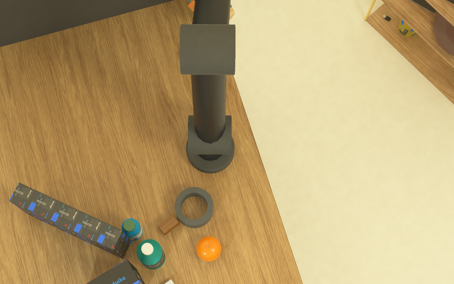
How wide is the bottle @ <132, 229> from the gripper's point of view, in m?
0.05 m
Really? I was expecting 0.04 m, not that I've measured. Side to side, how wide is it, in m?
0.05 m
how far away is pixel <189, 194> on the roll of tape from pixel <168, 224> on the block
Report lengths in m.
0.1 m
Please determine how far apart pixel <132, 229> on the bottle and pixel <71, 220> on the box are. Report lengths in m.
0.17 m
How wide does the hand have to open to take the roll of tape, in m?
0.11 m
